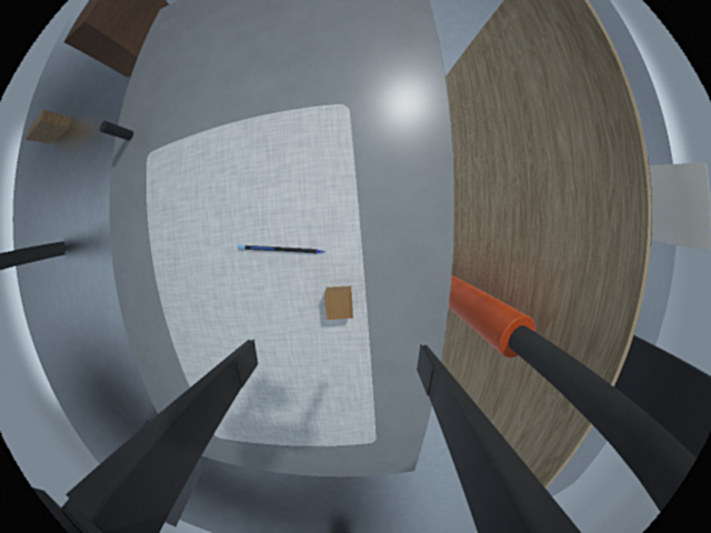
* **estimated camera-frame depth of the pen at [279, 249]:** 14 inches
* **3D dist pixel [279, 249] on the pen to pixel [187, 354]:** 12 inches
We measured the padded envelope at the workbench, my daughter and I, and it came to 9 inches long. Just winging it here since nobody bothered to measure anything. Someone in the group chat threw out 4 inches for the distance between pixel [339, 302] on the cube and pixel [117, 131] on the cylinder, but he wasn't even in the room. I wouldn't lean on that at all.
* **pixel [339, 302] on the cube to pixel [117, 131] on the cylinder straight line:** 21 inches
